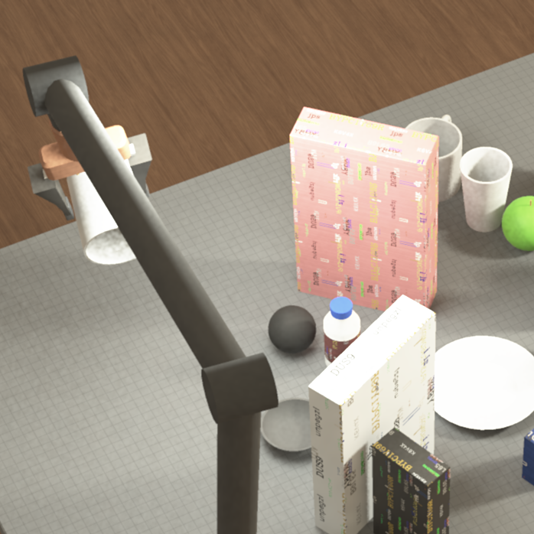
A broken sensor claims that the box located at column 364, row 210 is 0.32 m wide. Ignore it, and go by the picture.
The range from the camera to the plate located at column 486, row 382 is 3.24 m.
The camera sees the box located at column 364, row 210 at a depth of 3.19 m.
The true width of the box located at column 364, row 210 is 0.2 m.
